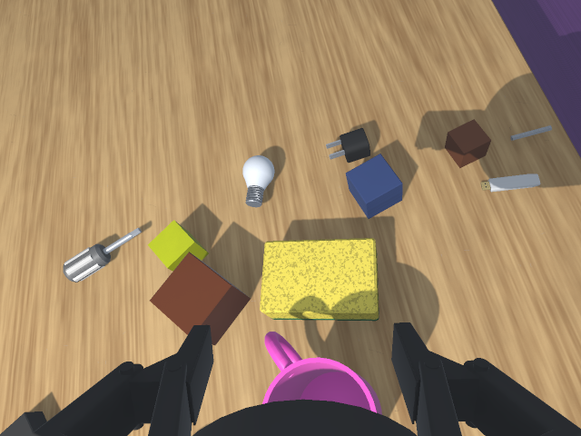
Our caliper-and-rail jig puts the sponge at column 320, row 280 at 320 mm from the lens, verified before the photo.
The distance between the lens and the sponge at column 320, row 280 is 320 mm.
